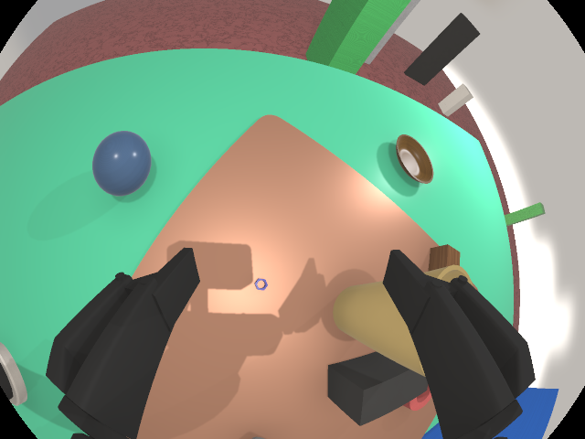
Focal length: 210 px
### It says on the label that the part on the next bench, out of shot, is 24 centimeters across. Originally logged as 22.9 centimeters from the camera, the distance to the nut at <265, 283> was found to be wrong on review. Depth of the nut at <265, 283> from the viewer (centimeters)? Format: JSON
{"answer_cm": 16.8}

